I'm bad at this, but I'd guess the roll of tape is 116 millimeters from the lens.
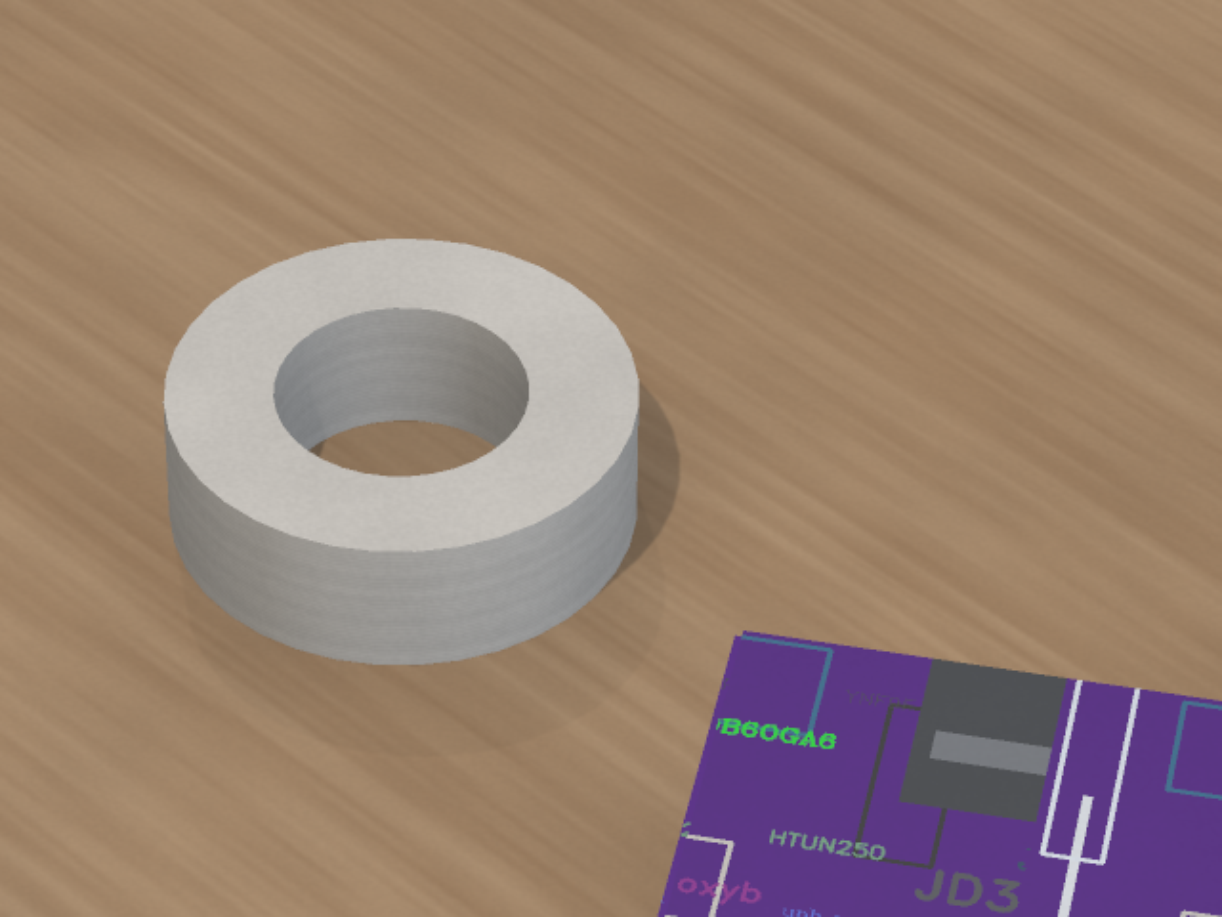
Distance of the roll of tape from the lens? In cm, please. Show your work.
Real size ≈ 5.8 cm
Opposite edges: (167, 451), (636, 451)
Apparent size = 636 - 167 = 469 px
Focal length ≈ 6220 px
Distance from the camera = focal length × real size / apparent size = 6220 × 5.8 / 469 = 76.9 cm
